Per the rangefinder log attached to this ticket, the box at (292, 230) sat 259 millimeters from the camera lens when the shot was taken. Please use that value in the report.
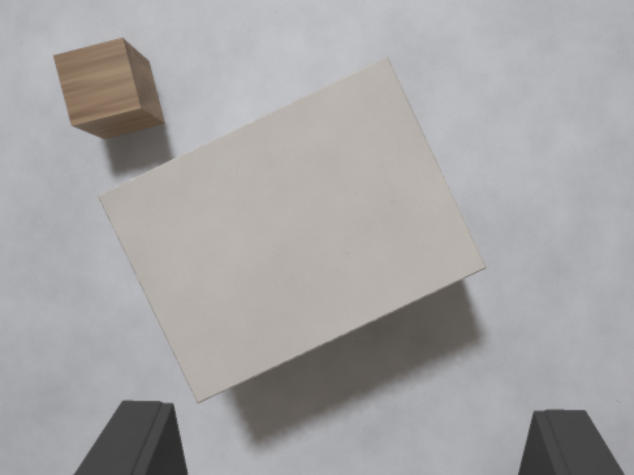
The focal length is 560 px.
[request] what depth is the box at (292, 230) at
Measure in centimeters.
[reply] 25.9 cm
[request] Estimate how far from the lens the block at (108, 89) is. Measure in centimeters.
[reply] 30.2 cm
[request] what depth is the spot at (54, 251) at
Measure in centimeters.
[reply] 34.2 cm
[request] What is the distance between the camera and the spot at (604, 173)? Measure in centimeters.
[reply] 32 cm
